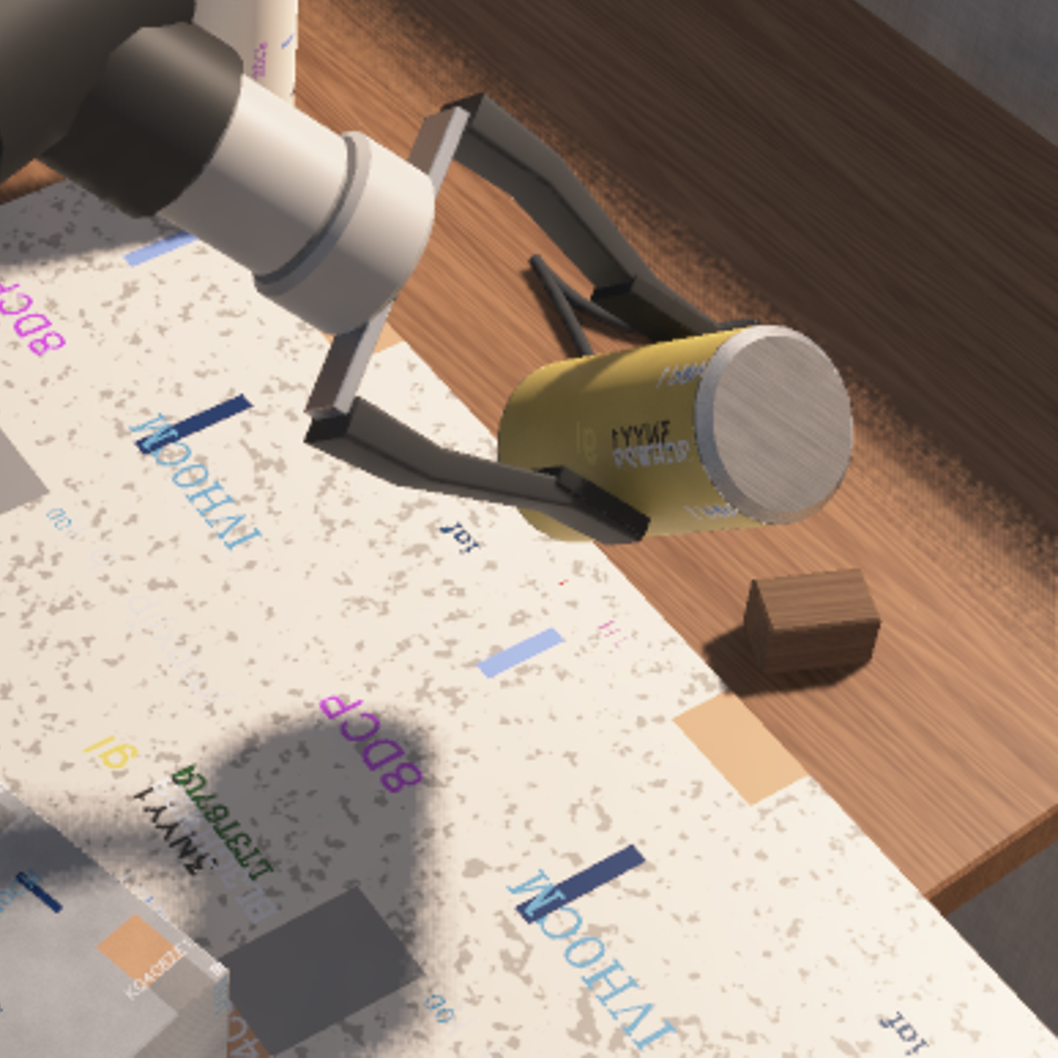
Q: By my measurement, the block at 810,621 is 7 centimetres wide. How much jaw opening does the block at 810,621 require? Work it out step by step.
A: Actual size = 7.0 cm (as stated)
No estimate is needed, so the answer is 7.0 cm.
